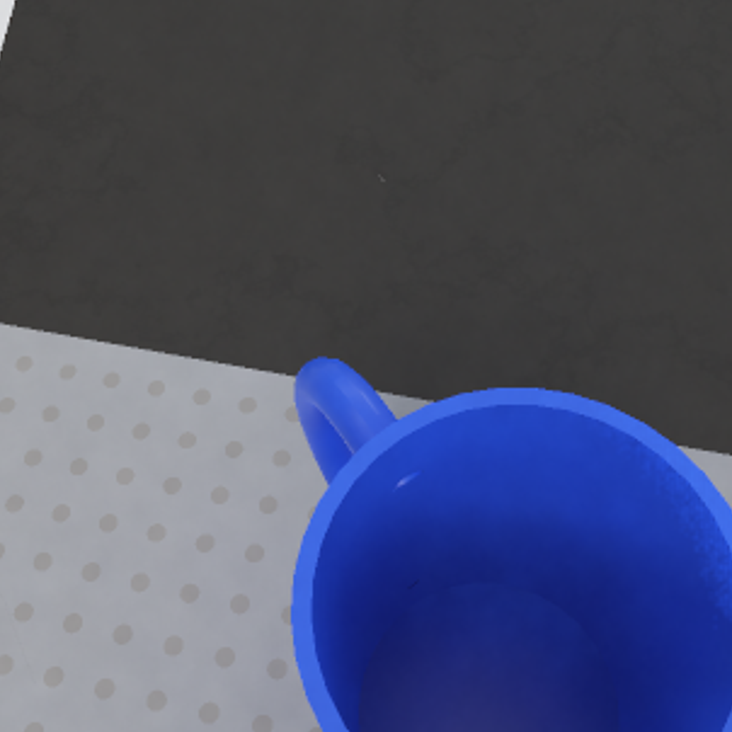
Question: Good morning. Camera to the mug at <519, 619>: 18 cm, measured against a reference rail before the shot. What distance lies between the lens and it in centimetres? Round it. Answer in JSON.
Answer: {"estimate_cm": 18}

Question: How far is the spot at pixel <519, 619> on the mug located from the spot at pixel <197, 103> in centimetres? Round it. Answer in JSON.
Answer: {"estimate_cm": 14}

